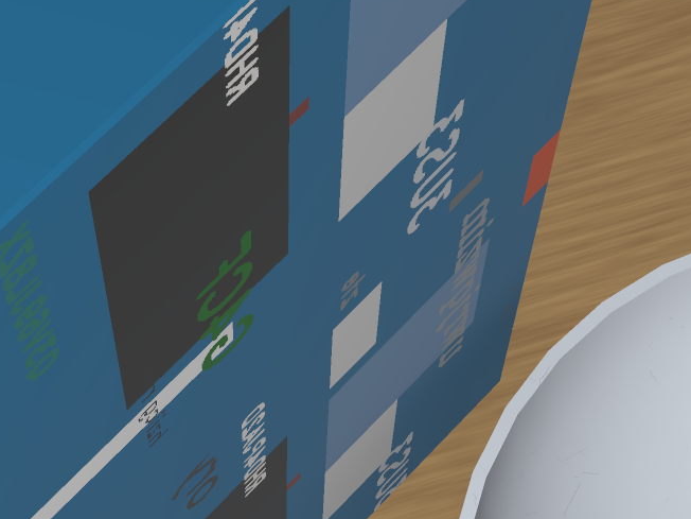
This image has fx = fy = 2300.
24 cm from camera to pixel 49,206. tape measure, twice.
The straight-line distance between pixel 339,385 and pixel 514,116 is 5.8 cm.
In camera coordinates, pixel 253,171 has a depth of 28.3 cm.
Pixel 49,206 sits 24 cm from the camera.
